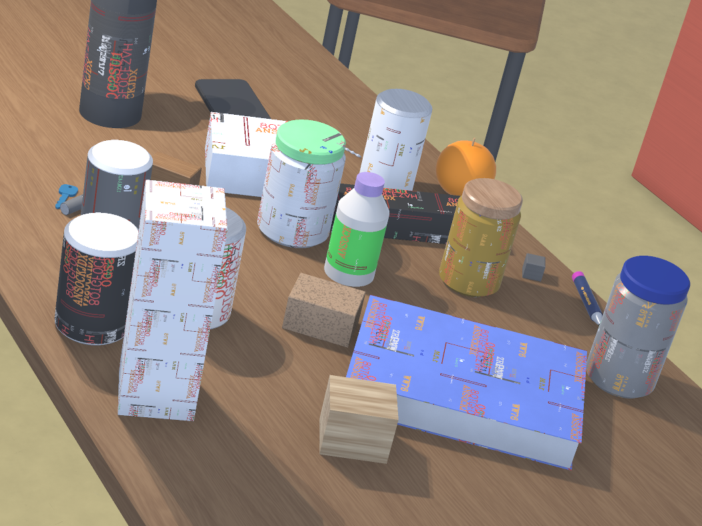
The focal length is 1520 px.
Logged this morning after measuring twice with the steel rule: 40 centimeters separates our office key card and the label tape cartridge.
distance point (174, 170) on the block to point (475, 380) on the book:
45 centimeters
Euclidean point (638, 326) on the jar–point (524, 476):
20 centimeters
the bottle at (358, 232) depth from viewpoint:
160 centimeters
